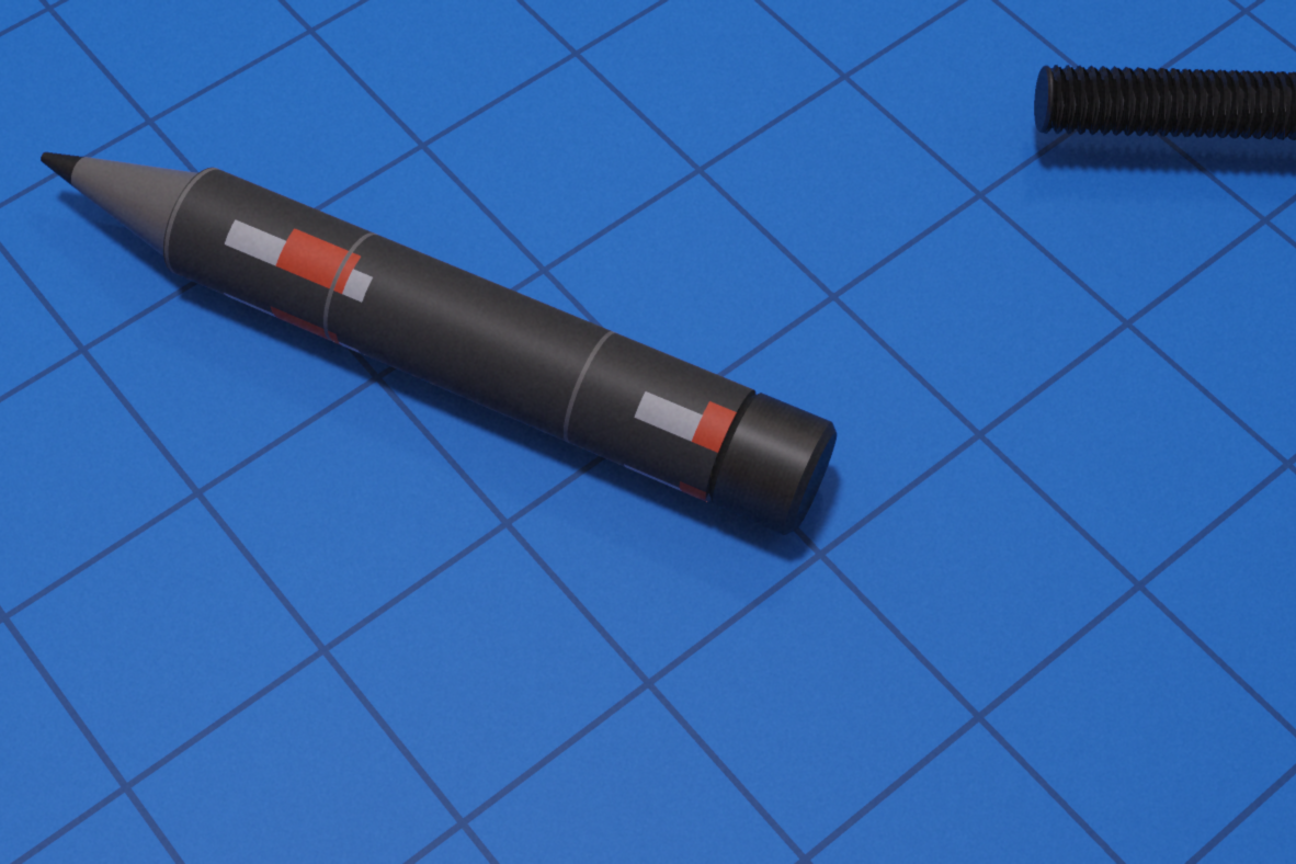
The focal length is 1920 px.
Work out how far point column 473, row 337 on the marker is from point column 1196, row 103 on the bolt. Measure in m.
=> Just about 0.109 meters.
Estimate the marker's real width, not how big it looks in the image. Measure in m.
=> Roughly 0.015 meters.
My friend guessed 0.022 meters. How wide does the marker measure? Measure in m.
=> Somewhere near 0.015 meters.
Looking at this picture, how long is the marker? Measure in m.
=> Estimated 0.119 meters.
